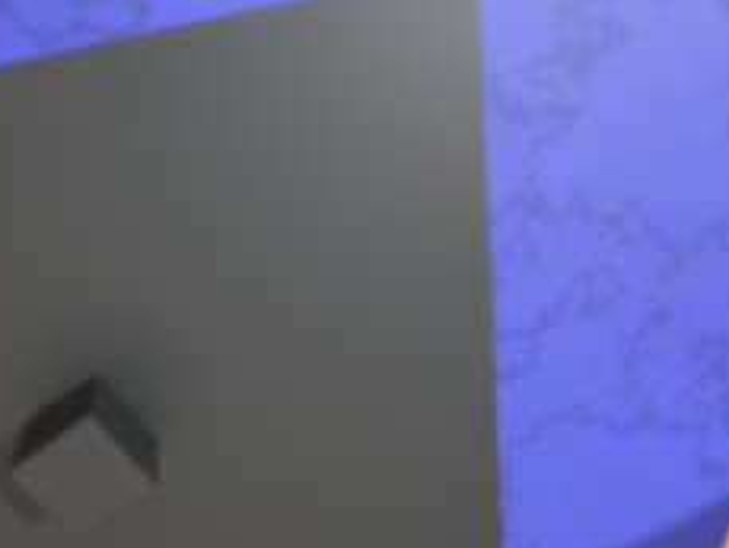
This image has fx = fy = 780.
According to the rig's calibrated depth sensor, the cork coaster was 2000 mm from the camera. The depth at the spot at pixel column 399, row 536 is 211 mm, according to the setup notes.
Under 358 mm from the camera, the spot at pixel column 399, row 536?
yes
